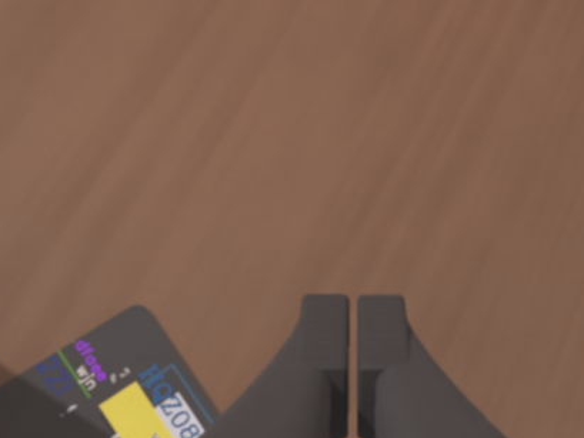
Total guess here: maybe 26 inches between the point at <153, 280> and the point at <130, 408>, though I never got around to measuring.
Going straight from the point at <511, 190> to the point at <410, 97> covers 1.5 inches.
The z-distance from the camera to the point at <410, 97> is 10 inches.
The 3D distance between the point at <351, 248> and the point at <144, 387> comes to 2.4 inches.
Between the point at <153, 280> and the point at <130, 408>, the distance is 1.2 inches.
